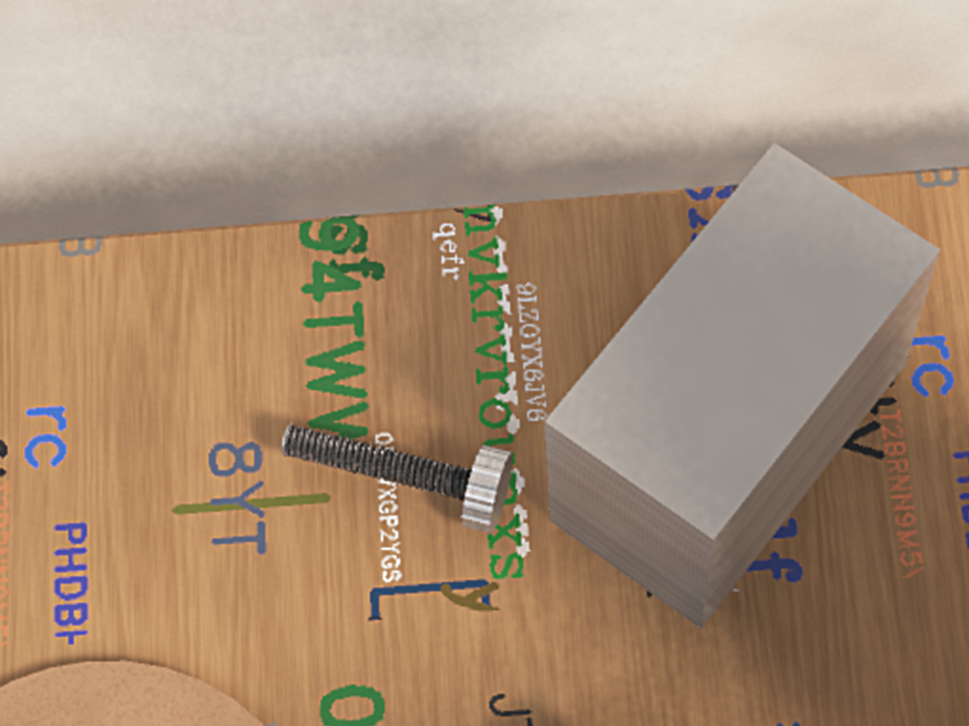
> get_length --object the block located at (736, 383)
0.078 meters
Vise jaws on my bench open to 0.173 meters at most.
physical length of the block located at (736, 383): 0.078 meters
